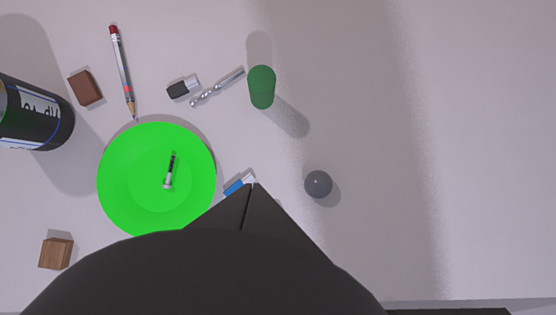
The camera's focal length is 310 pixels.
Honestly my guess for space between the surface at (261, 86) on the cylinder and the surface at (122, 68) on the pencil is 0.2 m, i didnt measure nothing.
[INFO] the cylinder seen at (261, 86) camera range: 0.319 m
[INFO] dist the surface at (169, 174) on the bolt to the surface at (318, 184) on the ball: 0.181 m
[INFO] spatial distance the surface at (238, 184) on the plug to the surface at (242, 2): 0.239 m
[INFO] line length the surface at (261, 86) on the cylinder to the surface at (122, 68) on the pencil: 0.193 m
